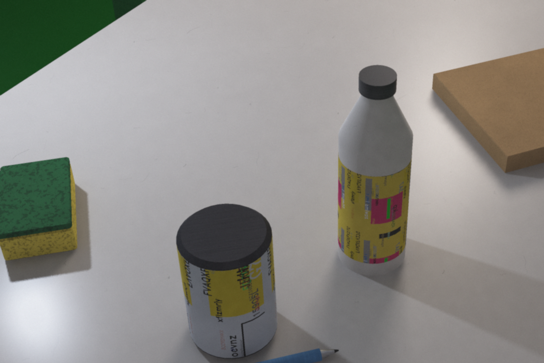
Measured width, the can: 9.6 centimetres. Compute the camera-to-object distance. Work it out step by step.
True size = 9.6 cm (as stated)
Opposite edges: (182, 285), (274, 277)
Size in the image = √((274 − 182)² + (285 − 277)²) = 92 px
Focal length ≈ 920 px
Distance from the camera = focal length × true size / size in the image = 920 × 9.6 / 92 = 96.0 cm
